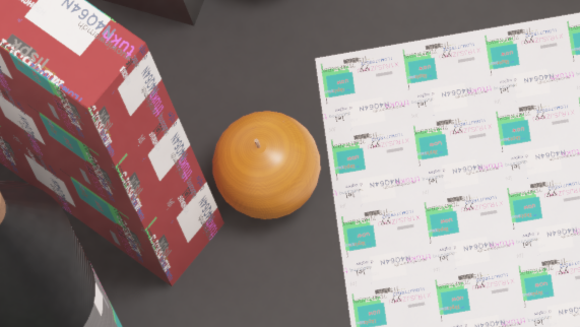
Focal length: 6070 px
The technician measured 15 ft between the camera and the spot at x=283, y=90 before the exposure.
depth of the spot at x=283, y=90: 15 ft
